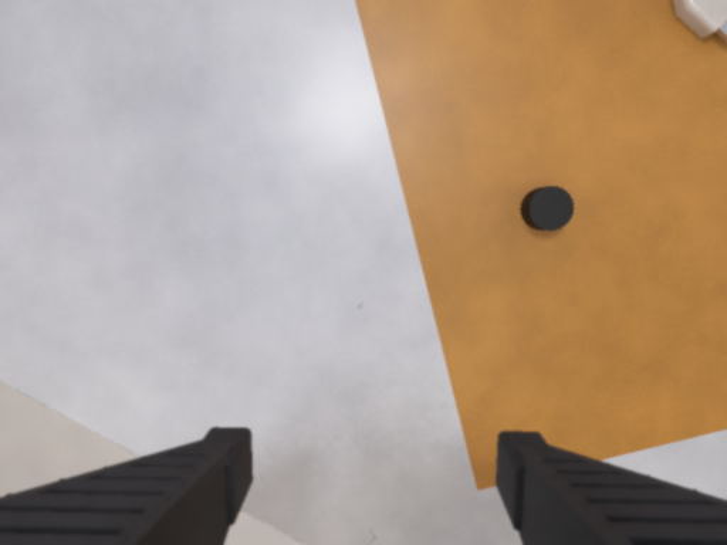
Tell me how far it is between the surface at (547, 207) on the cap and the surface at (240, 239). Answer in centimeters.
12.5 cm.
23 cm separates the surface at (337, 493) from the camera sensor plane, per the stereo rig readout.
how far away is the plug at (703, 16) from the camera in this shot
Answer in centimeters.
19.9 cm.
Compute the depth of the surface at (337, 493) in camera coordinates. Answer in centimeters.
23 cm.
